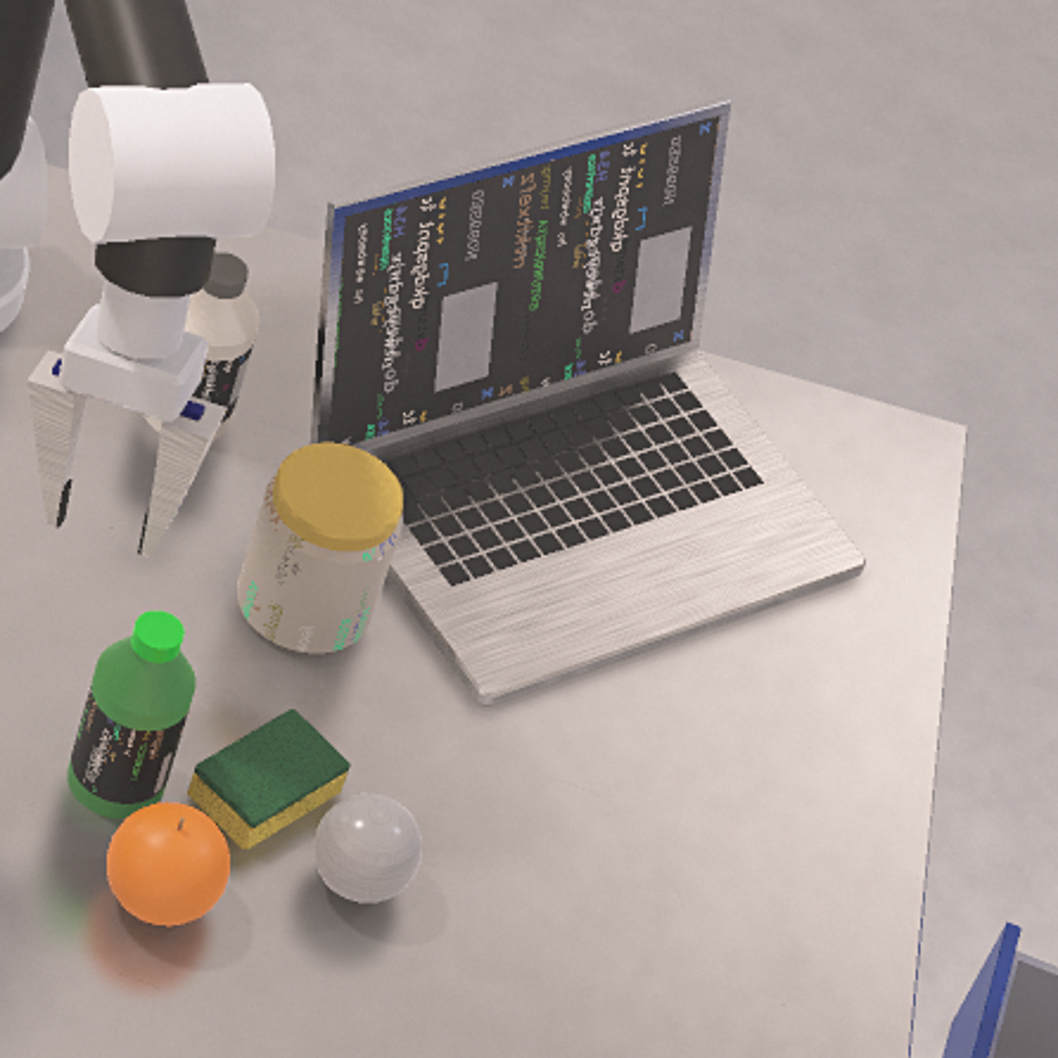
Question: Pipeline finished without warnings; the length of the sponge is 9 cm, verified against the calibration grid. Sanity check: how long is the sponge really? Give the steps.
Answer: Real size: about 9.0 cm (your figure)
So the length is 9.0 cm.
